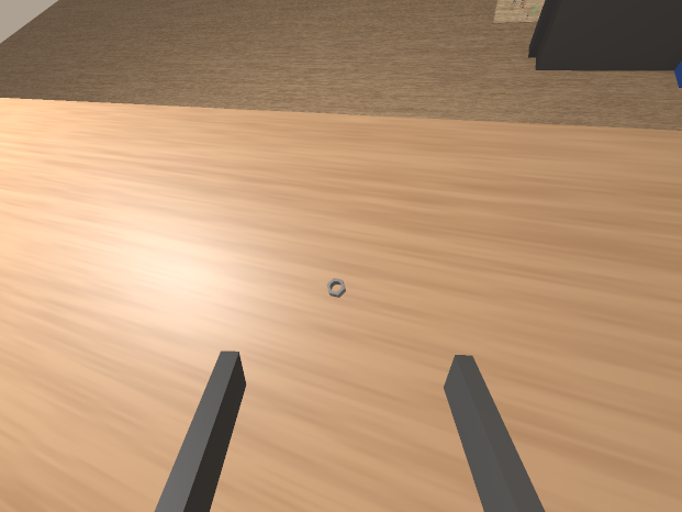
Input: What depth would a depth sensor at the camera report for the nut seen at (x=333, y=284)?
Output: about 17.6 cm
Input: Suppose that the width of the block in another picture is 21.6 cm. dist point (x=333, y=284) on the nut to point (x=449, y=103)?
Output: about 156.8 cm
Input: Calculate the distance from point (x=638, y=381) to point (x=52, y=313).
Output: about 33.8 cm
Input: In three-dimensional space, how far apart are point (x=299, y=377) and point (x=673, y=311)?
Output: about 18.4 cm
